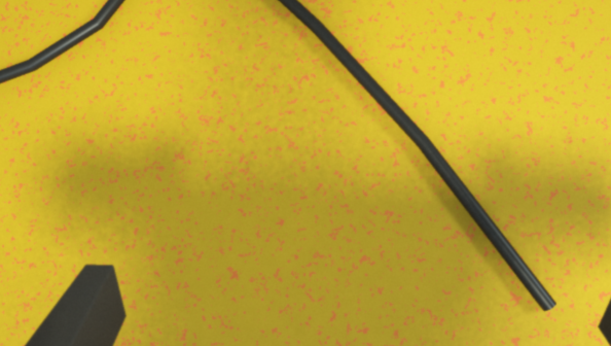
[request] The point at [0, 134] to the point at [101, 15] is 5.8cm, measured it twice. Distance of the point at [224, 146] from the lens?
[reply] 16.9cm.
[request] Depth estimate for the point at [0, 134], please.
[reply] 17.8cm.
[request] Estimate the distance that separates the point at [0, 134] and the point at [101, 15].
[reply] 5.8cm.
